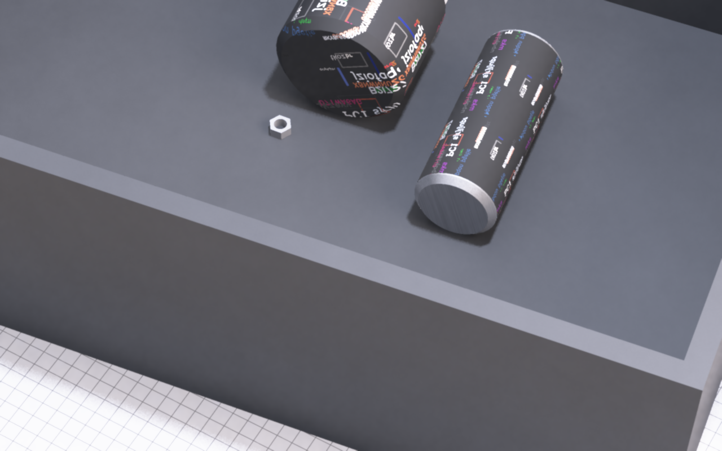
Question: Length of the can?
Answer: approx. 0.14 meters

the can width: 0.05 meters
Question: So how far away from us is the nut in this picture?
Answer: approx. 1.31 meters

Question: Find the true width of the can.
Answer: 0.05 meters

